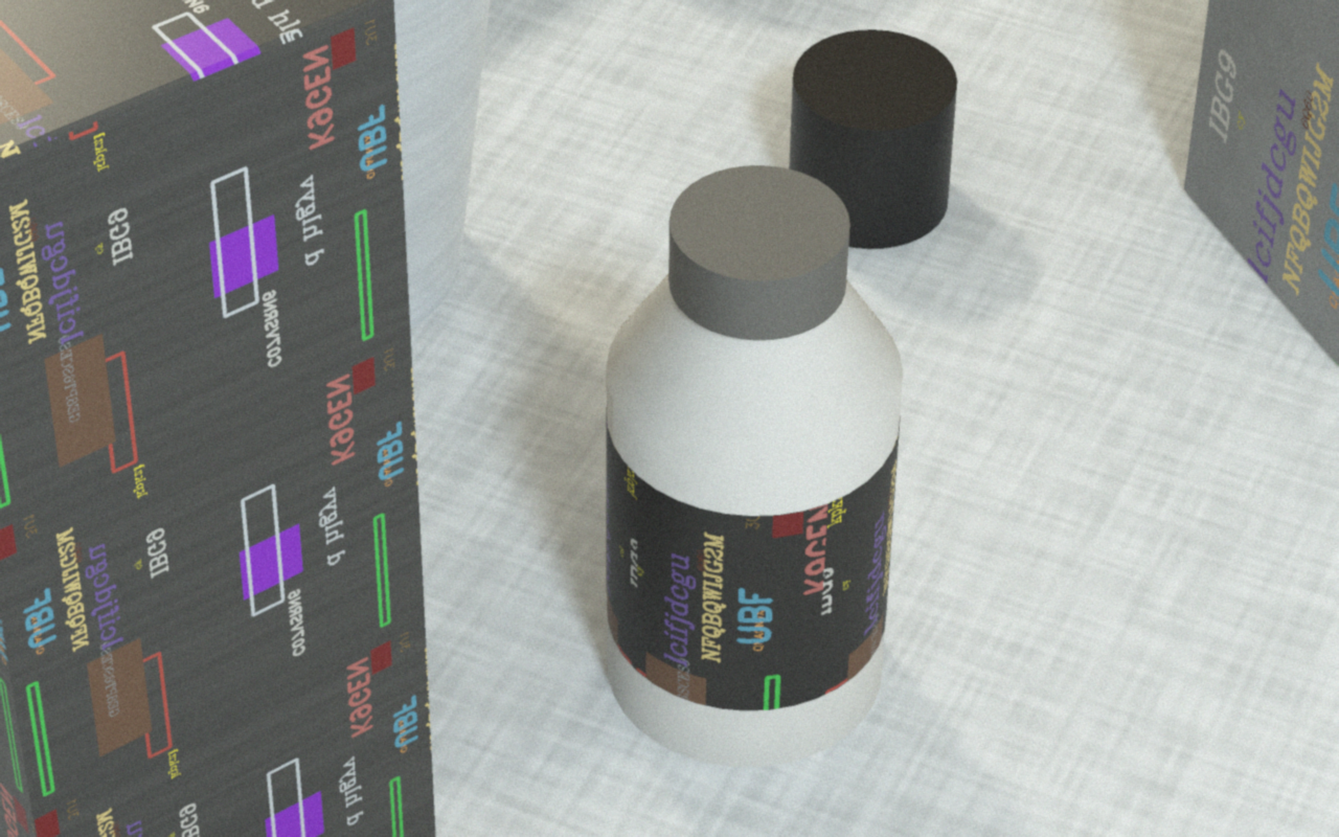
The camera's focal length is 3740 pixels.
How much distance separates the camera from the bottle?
0.625 m.
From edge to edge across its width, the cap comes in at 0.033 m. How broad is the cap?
0.033 m.
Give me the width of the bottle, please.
0.049 m.
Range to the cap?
0.749 m.
